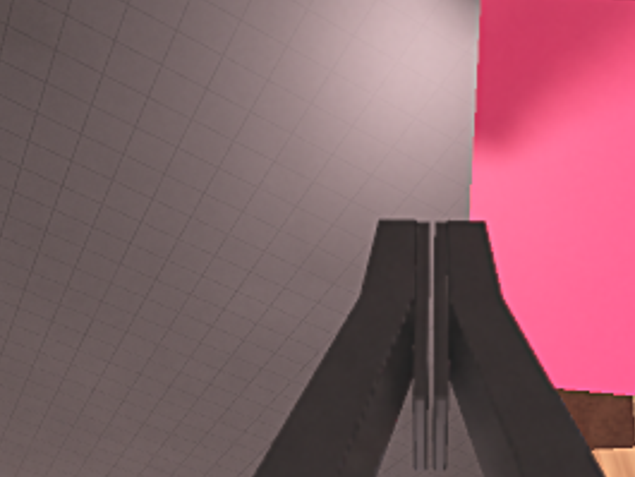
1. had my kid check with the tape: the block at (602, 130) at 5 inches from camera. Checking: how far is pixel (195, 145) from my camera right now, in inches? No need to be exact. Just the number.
7
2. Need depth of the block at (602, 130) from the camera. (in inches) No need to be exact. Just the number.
5
